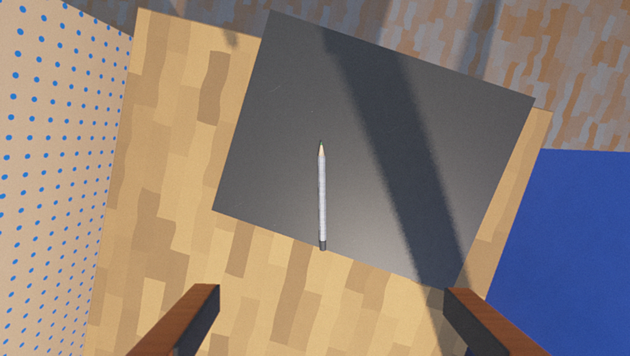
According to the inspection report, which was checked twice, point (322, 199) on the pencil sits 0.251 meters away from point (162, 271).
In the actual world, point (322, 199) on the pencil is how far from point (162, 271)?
0.251 meters
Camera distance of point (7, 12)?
0.43 meters
